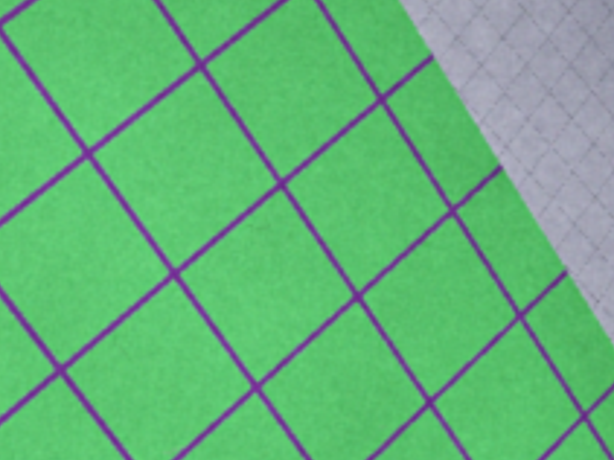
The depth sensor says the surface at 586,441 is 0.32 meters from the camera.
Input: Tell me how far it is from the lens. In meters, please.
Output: 0.32
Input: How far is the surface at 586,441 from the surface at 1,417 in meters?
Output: 0.171
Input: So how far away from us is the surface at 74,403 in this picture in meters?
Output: 0.245
